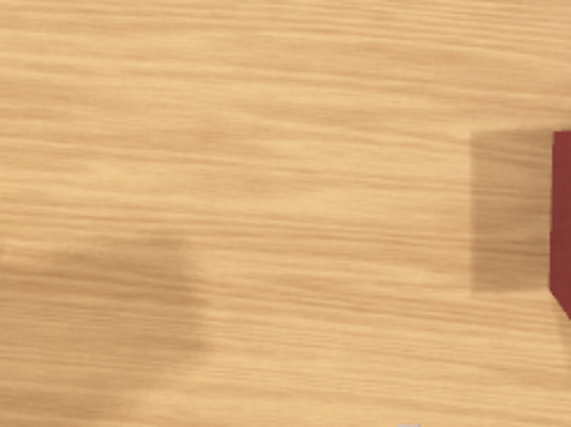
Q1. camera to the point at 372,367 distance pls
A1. The depth is 233 millimeters.

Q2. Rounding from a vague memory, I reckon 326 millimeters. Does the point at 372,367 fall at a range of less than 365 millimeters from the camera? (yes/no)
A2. Yes.

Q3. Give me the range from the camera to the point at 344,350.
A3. Approximately 231 millimeters.

